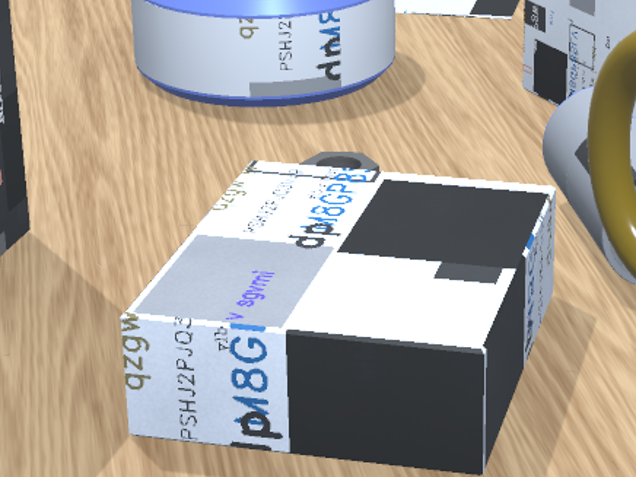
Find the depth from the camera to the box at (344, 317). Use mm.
about 396mm
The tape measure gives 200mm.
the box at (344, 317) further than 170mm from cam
yes
